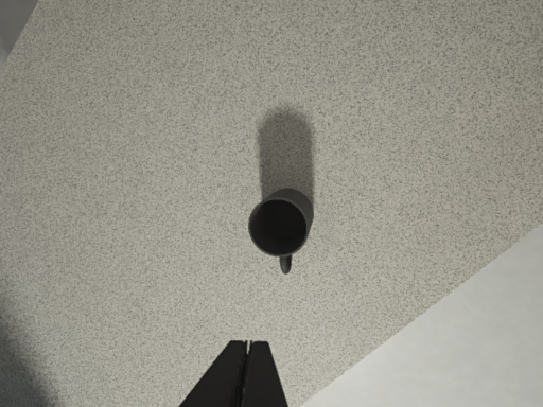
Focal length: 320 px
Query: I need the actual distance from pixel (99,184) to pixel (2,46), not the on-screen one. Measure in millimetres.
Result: 1443 mm
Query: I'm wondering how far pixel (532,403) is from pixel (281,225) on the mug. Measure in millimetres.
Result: 1474 mm
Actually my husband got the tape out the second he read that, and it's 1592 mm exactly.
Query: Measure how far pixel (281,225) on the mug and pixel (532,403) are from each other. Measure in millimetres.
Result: 1592 mm
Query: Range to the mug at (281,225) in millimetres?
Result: 530 mm
